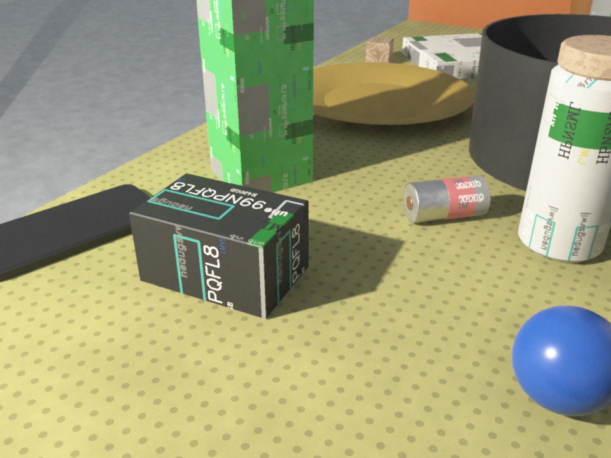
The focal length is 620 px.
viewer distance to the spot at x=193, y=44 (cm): 380
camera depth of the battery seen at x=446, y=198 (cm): 49
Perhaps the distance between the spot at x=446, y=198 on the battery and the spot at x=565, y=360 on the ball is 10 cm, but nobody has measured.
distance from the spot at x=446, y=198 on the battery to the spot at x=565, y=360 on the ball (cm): 20
